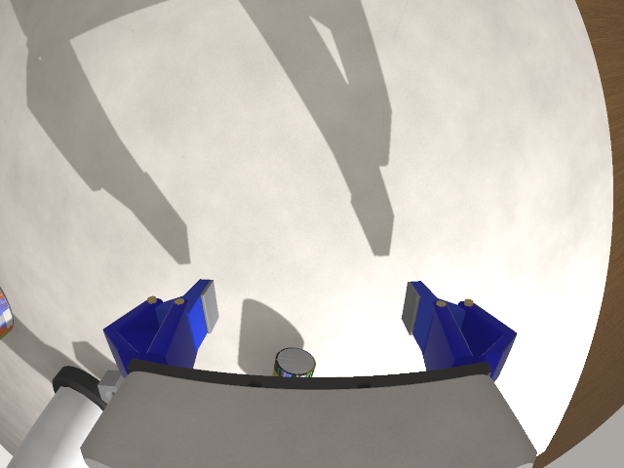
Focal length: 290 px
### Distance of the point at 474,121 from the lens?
138 millimetres

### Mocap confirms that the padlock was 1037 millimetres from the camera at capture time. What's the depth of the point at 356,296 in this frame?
171 millimetres

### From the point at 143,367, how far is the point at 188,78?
135 millimetres

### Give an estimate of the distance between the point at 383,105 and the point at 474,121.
55 millimetres

